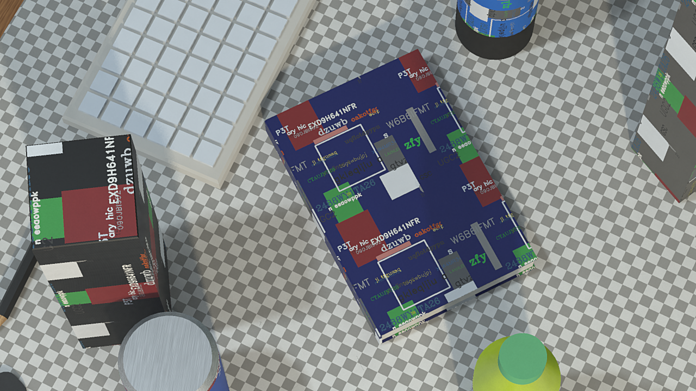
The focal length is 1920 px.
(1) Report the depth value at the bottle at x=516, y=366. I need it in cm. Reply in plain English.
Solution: About 119.5 centimeters.
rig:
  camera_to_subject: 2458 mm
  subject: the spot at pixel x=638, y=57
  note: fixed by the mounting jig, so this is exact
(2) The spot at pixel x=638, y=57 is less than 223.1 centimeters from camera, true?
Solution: No
